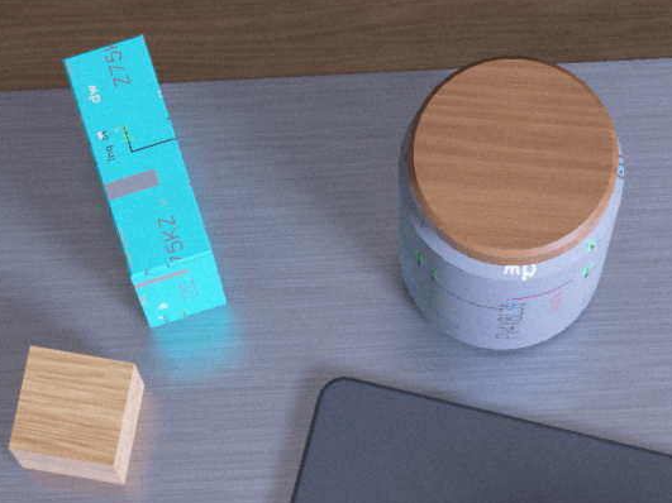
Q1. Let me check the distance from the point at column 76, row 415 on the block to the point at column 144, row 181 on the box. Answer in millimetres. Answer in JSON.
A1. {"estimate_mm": 86}

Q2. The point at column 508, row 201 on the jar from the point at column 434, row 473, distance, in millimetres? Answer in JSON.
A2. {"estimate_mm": 138}

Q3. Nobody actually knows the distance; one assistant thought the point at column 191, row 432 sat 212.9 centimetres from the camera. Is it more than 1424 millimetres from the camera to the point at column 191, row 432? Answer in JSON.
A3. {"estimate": false}

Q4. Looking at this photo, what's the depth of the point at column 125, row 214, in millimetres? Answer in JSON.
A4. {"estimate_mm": 936}

